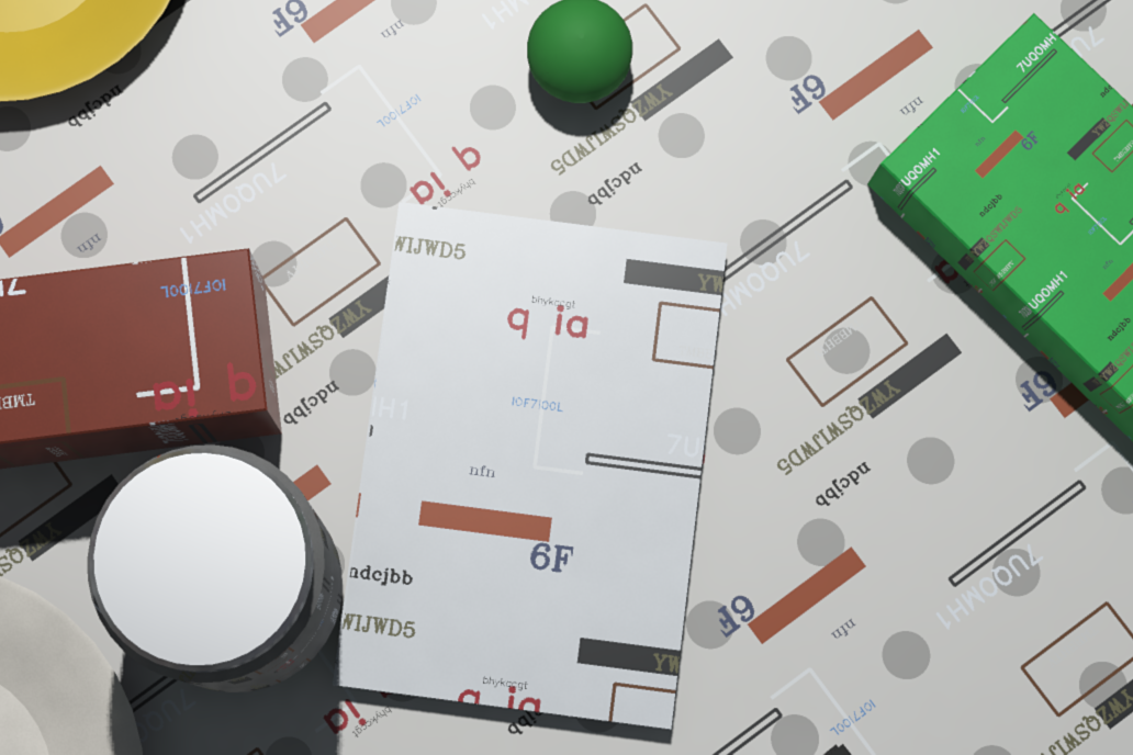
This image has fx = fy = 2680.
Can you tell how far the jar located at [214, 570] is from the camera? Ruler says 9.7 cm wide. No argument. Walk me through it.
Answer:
Actual size ≈ 9.7 cm (as stated)
Edges: (179, 679), (254, 454)
Size in the image = √((254 - 179)² + (679 - 454)²) = 237 px
Depth = focal length × actual size / size in the image = 2680 × 9.7 / 237 = 109.7 cm
